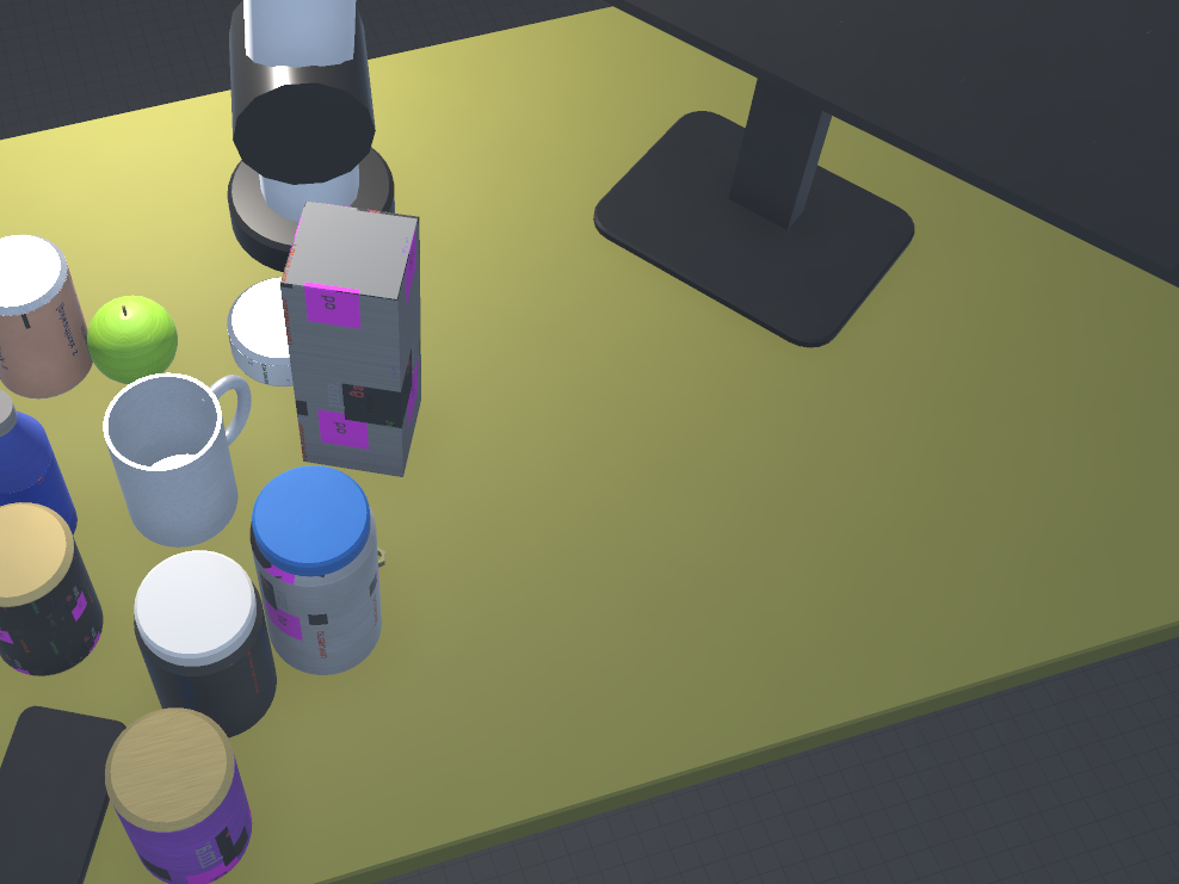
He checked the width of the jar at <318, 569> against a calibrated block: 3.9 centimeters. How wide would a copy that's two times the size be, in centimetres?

7.8 centimeters.

